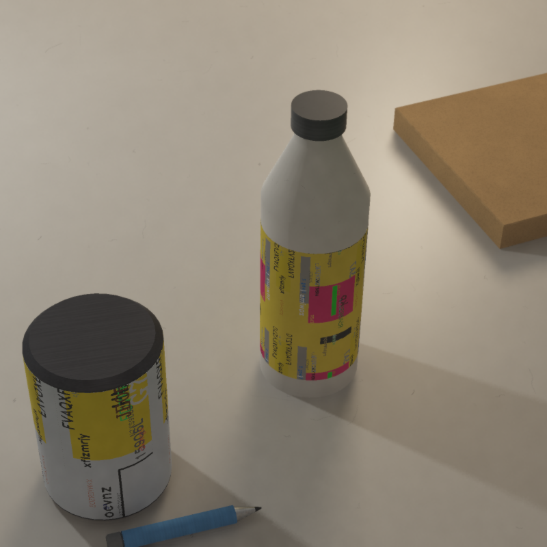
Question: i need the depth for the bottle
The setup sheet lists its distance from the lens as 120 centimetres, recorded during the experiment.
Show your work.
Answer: Depth ≈ 120.0 cm, as given
Answer: 120.0 cm
